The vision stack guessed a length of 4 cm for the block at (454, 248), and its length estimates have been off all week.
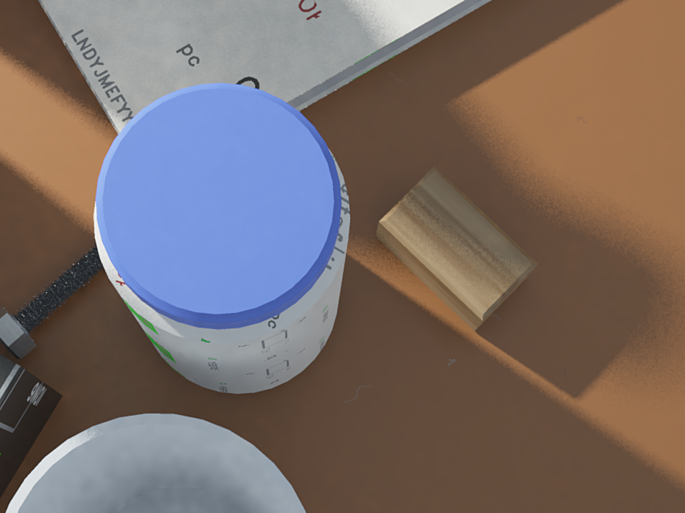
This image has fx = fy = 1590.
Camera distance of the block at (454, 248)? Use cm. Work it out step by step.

Actual size ≈ 4.8 cm
Edge pixels: (402, 198), (506, 298)
Apparent size = √((506 − 402)² + (298 − 198)²) = 144 px
Distance from the camera = focal length × actual size ÷ apparent size = 1590 × 4.8 ÷ 144 = 53.0 cm
